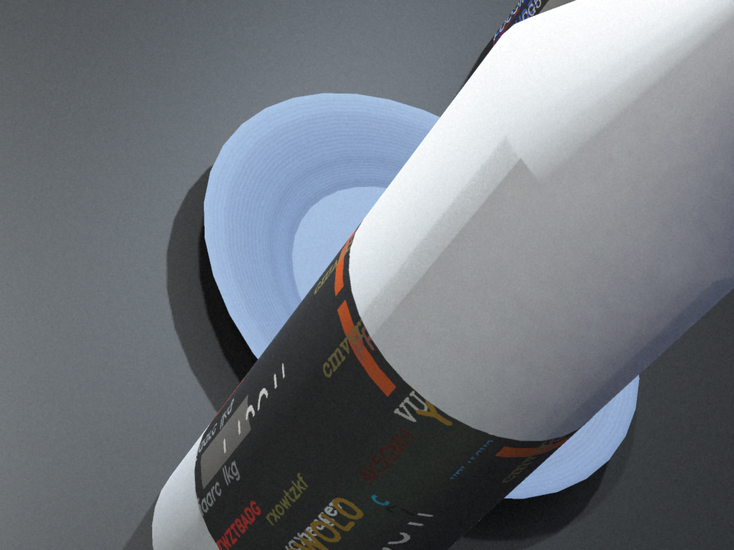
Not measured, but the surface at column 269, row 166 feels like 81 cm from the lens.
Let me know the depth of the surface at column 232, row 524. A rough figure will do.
approx. 47 cm
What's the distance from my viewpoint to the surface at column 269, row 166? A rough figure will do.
approx. 64 cm
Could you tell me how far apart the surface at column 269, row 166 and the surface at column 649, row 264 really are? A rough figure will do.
approx. 32 cm
